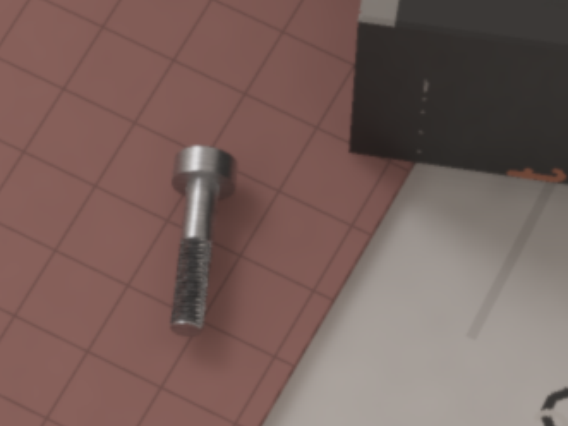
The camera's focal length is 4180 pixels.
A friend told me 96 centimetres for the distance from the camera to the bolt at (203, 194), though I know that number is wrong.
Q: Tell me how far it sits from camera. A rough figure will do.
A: 74 centimetres.
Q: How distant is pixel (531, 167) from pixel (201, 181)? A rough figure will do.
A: 6 centimetres.
